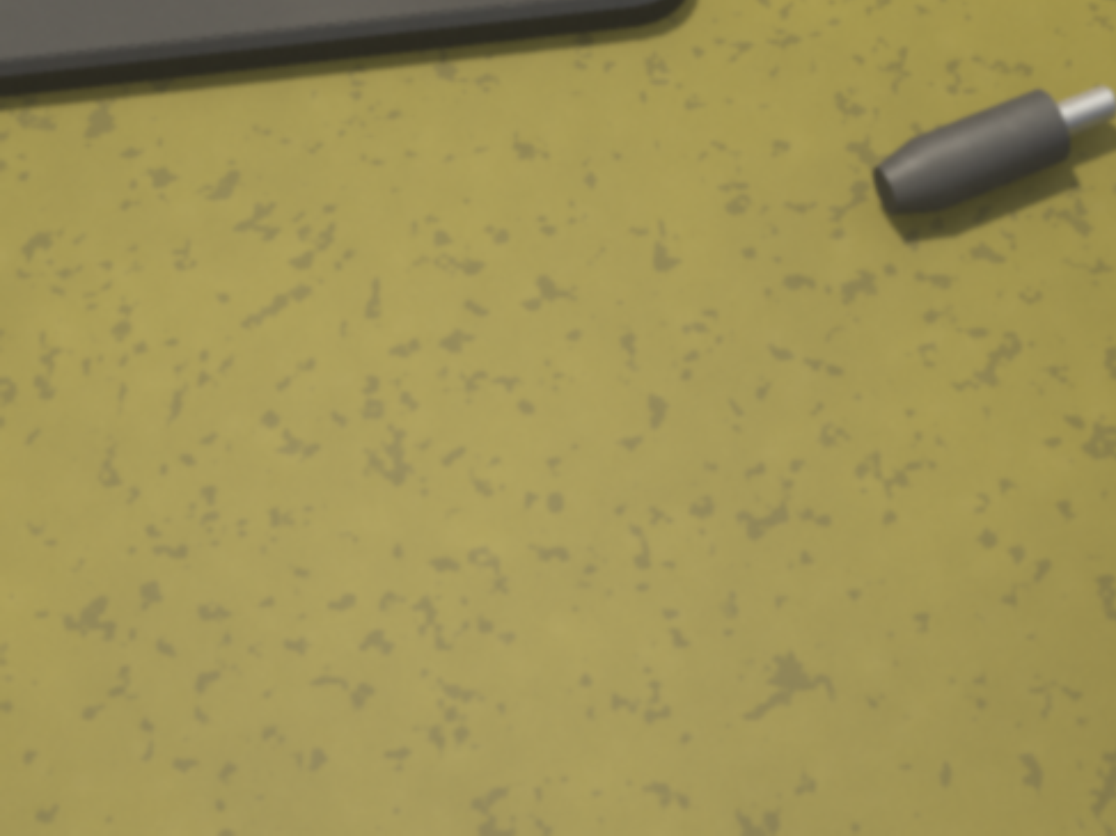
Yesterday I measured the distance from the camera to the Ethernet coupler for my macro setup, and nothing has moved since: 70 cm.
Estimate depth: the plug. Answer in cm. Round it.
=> 31 cm.
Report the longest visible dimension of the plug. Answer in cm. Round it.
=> 4 cm.
